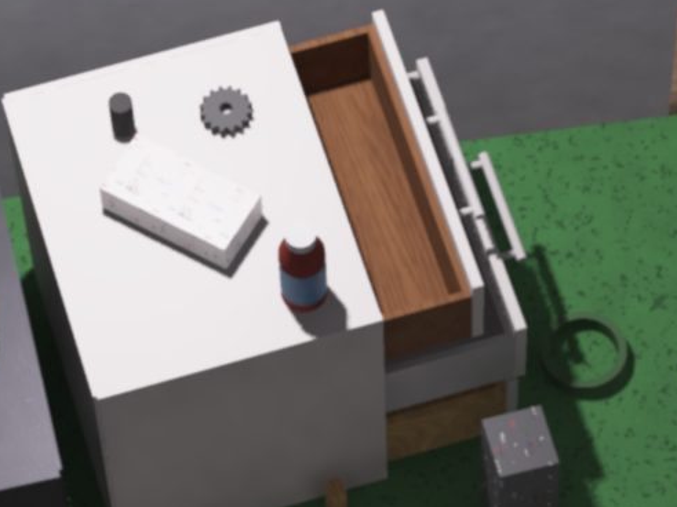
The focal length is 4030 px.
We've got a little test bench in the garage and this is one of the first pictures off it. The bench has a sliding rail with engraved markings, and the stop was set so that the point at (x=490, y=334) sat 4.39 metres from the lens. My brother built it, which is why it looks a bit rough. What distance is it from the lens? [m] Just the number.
4.39
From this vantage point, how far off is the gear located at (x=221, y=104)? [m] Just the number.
4.24
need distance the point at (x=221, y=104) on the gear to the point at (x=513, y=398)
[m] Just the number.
0.48
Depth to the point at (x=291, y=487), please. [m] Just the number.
4.4
